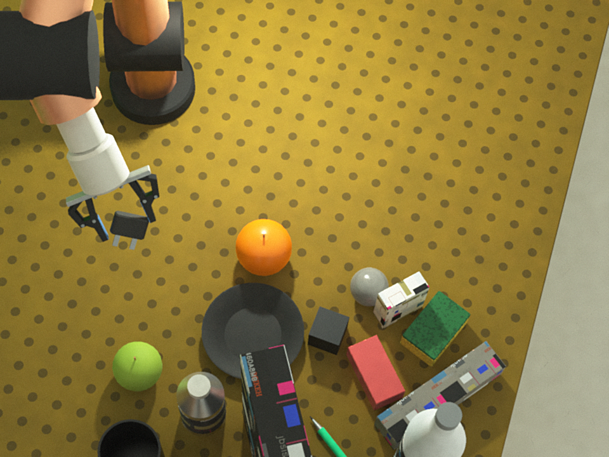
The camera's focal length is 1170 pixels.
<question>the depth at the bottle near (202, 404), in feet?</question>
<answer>roughly 5.1 feet</answer>
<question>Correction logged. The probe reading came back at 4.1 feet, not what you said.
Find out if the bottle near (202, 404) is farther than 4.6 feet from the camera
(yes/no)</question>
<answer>no</answer>
